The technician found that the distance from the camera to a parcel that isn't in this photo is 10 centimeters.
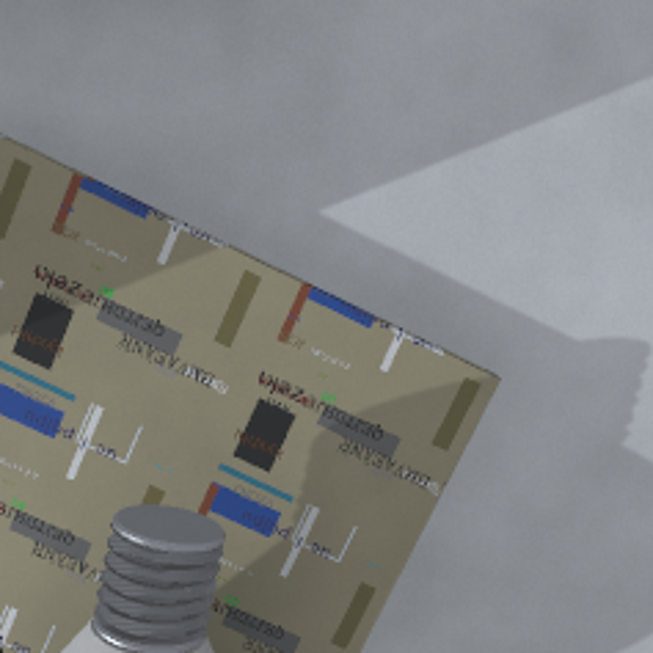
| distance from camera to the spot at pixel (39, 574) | 23 centimeters |
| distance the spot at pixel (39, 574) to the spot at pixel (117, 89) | 12 centimeters |
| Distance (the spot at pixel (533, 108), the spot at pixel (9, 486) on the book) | 16 centimeters |
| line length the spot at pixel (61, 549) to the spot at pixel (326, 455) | 7 centimeters |
